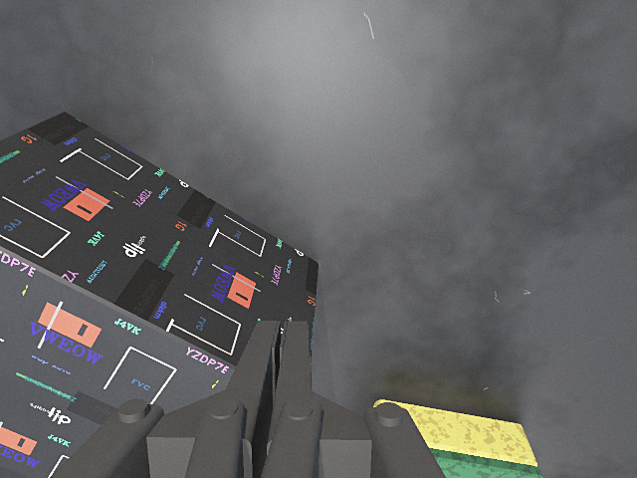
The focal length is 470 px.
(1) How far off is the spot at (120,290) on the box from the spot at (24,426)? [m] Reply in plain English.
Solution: It's about 0.057 m.
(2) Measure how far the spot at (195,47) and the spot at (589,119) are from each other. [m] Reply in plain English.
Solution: The distance is about 0.136 m.
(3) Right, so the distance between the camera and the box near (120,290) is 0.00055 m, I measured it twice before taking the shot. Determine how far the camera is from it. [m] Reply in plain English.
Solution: About 0.121 m, going by the photo. Is 0.00055 m a typo?
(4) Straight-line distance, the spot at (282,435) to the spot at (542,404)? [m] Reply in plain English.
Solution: 0.198 m
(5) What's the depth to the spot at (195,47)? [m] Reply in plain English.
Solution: The spot at (195,47) sits about 0.158 m away.
